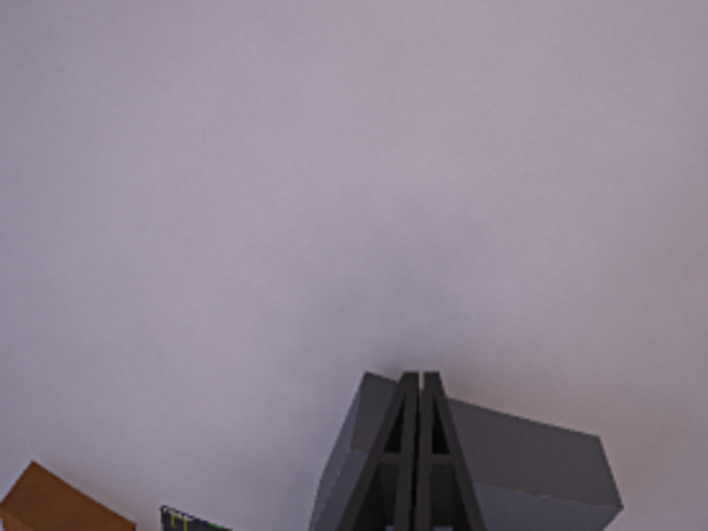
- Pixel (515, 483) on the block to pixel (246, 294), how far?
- About 8.8 centimetres
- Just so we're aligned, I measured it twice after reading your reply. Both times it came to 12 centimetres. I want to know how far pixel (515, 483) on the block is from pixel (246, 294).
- 12 centimetres
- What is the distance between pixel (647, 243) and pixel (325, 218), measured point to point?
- About 11.4 centimetres
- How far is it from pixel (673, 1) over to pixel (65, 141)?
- About 22.5 centimetres
